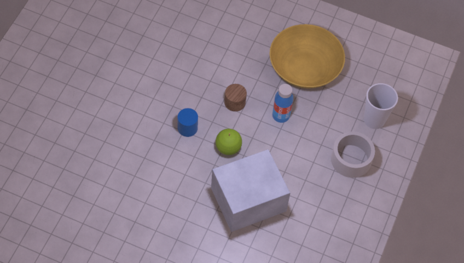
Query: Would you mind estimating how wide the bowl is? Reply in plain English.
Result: The physical width of the bowl comes out to 0.18 metres.
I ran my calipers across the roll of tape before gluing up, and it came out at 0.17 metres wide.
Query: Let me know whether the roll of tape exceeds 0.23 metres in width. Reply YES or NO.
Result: NO
